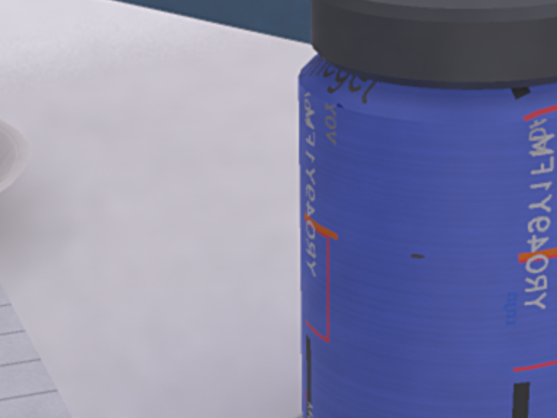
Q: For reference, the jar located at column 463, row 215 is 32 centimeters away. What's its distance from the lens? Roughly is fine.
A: 32 centimeters.
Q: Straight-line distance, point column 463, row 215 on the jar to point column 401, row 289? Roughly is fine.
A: 2 centimeters.
